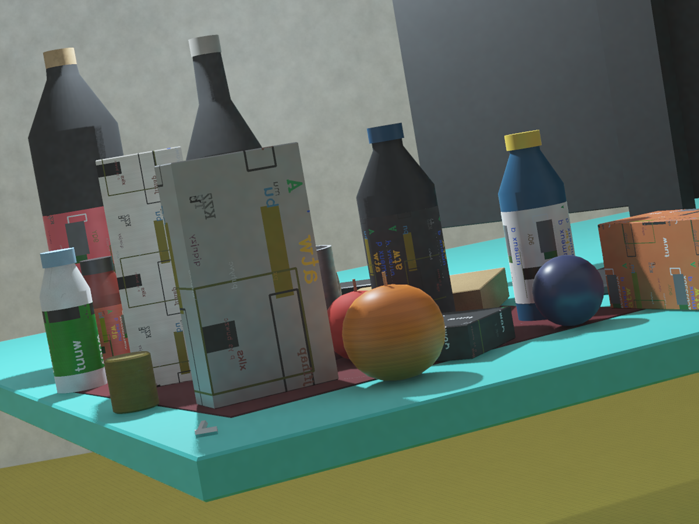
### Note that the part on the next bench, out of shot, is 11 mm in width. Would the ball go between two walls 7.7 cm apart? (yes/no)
yes

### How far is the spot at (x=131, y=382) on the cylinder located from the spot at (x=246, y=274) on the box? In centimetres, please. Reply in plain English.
Approximately 12.8 cm.

